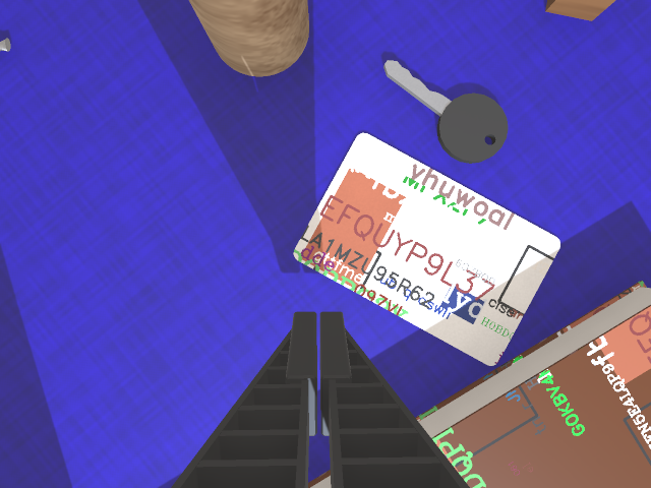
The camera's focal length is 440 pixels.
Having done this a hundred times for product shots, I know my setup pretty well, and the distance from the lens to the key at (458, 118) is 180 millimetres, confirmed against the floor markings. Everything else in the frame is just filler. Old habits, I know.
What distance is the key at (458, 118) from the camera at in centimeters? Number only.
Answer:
18
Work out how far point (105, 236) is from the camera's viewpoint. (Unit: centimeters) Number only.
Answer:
18.3
